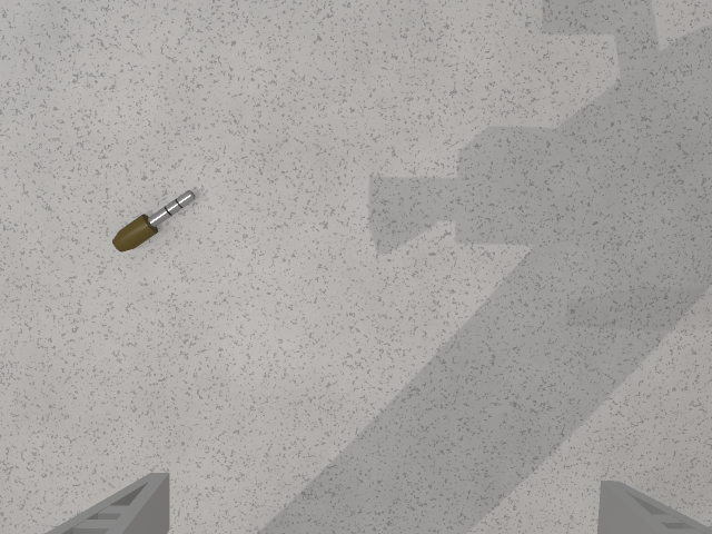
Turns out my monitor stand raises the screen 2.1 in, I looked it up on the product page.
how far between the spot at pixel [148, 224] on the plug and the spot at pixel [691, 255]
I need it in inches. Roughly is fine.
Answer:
approximately 13 in
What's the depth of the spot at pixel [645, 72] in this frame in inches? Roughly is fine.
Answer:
approximately 12 in
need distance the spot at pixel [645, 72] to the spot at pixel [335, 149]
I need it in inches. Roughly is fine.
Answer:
approximately 7 in
